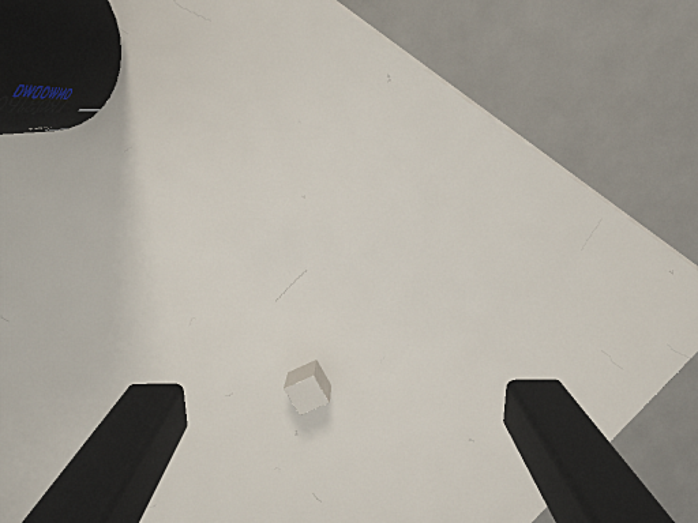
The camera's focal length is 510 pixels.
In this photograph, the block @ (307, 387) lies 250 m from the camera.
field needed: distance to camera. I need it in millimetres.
Roughly 246 mm. The 250 m figure must have the wrong number or unit.

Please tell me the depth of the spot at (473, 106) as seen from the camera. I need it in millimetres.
approximately 224 mm

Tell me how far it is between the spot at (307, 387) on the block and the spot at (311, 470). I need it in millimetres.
approximately 63 mm

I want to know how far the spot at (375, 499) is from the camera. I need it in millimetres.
approximately 284 mm

